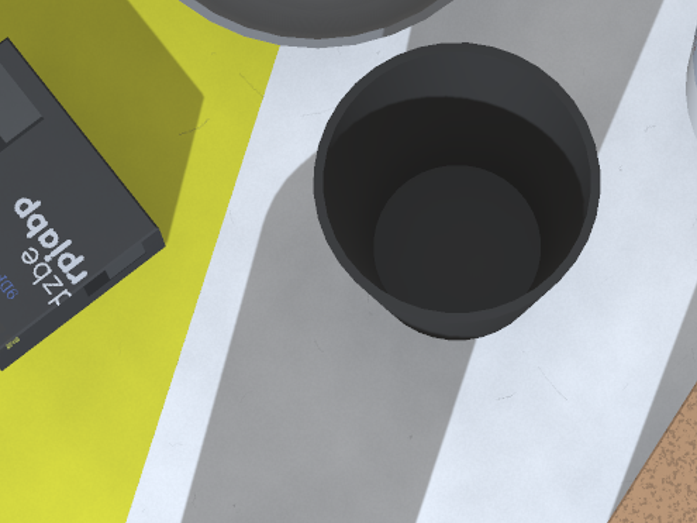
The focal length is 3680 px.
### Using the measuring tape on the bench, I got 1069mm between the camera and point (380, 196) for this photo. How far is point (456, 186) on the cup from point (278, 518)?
110mm

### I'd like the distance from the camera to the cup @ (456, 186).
1078mm

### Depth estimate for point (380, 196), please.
1069mm

